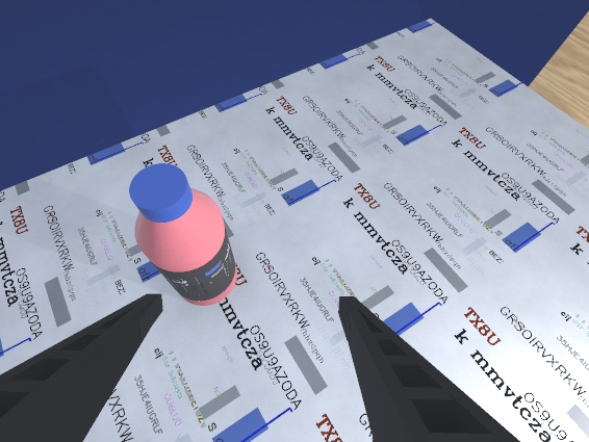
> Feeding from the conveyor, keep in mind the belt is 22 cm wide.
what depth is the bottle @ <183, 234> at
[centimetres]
18 cm
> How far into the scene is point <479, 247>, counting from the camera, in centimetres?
32 cm
